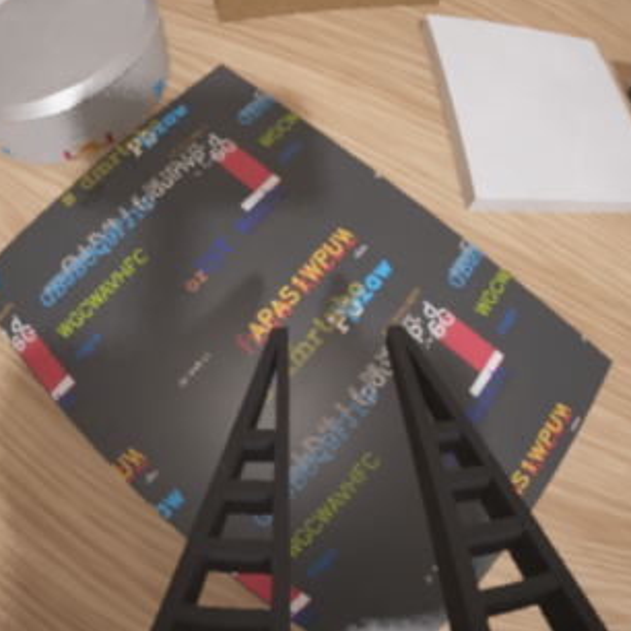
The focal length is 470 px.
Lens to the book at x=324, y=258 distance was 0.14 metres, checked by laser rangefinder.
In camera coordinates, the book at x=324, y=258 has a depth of 0.14 metres.
